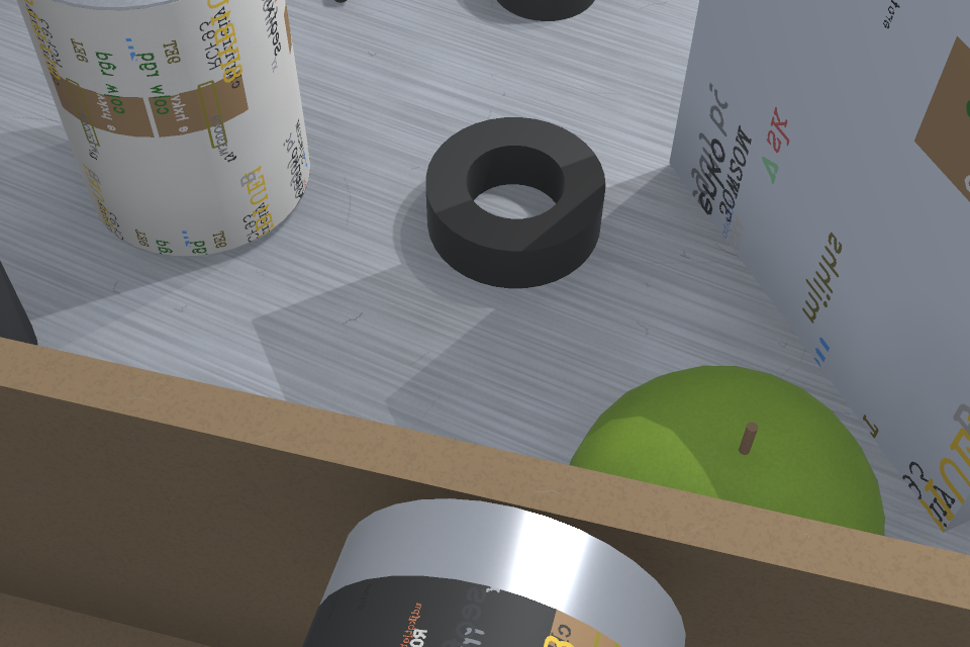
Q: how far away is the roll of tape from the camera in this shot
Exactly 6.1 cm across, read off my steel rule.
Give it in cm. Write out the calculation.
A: Real span = 6.1 cm (given)
Edge pixels: (426, 202), (603, 202)
Apparent span = 603 - 426 = 177 px
Focal length ≈ 1240 px
Depth = focal length × real span / apparent span = 1240 × 6.1 / 177 = 42.7 cm
